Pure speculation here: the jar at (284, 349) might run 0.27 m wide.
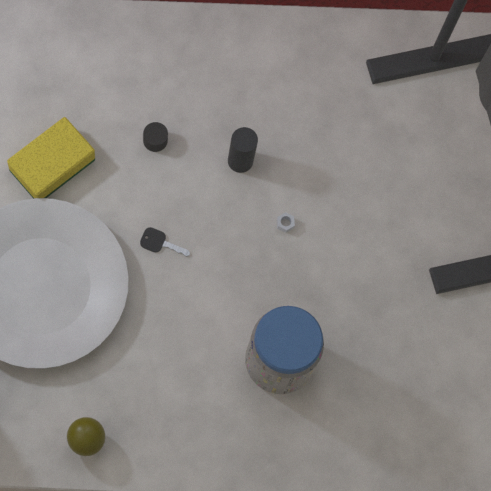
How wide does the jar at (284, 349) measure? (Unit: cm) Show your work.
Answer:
Distance from the camera ≈ 145.8 cm
Edges: (251, 333), (316, 366)
Size in the image = √((316 − 251)² + (366 − 333)²) = 73 px
Focal length ≈ 1380 px
True size = distance from the camera × size in the image / focal length = 145.8 × 73 / 1380 = 7.7 cm
